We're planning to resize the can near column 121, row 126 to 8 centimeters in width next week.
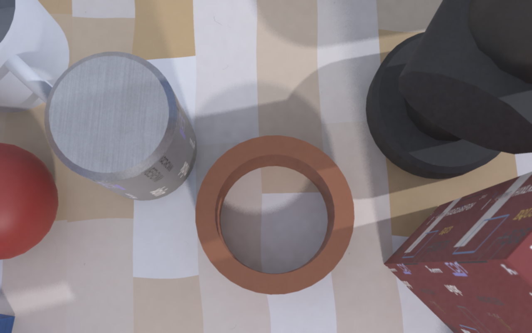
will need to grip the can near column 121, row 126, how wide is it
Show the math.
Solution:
Distance ≈ 35.4 cm
Edge pixels: (95, 182), (153, 65)
Apparent span = √((153 − 95)² + (182 − 65)²) = 131 px
Focal length ≈ 640 px
Physical span = distance × apparent span ÷ focal length = 35.4 × 131 ÷ 640 = 7.2 cm
